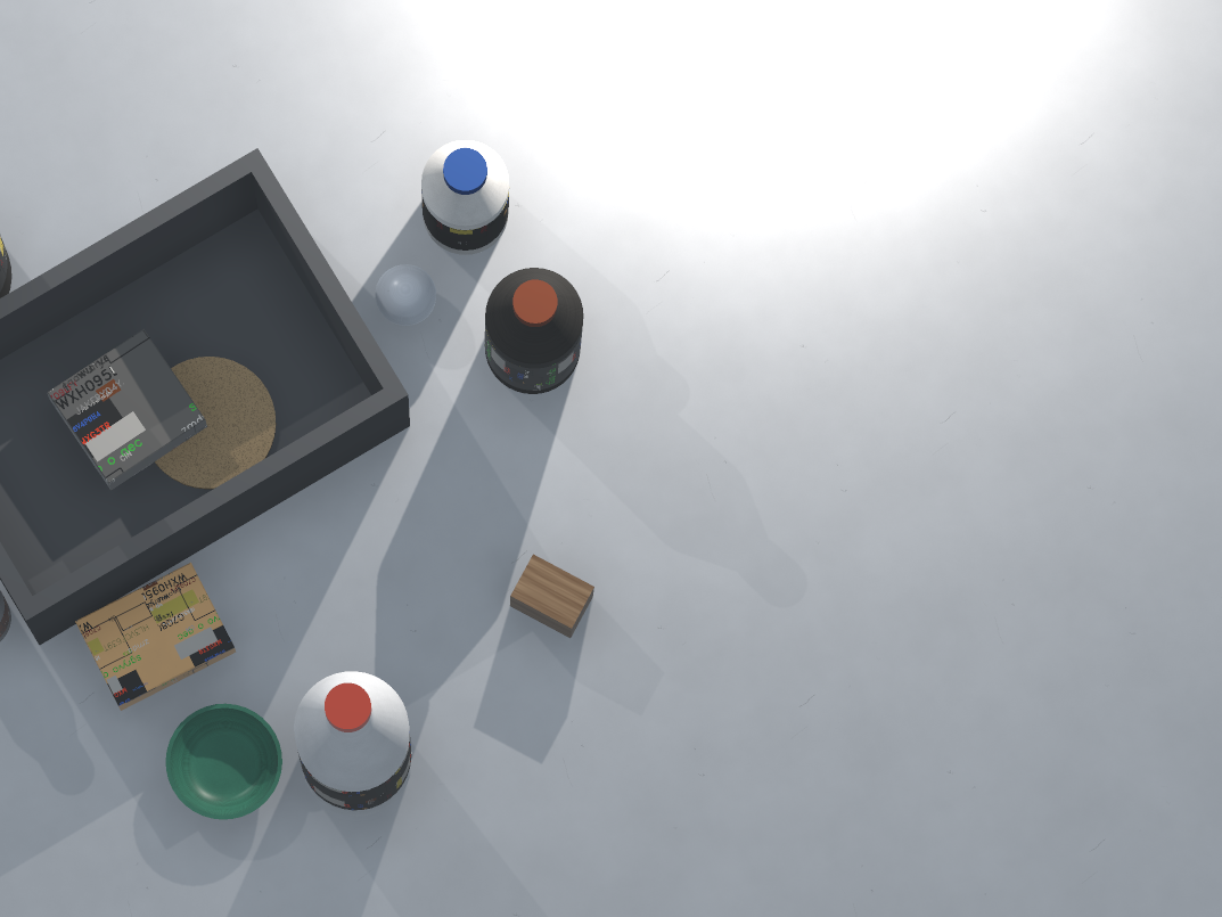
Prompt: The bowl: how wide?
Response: approximately 0.08 m

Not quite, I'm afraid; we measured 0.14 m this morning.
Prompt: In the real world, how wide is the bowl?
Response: 0.14 m

